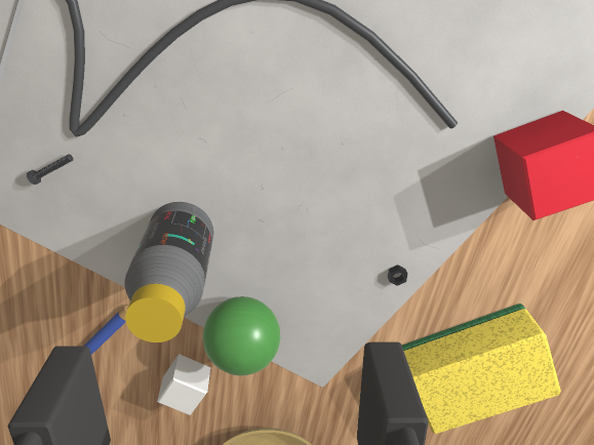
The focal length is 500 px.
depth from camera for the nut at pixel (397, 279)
382 millimeters
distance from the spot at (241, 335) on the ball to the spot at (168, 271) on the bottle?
86 millimeters
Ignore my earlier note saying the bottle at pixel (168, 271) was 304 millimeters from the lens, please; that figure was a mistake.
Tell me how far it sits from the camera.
277 millimeters
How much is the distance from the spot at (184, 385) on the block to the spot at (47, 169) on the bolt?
188 millimeters
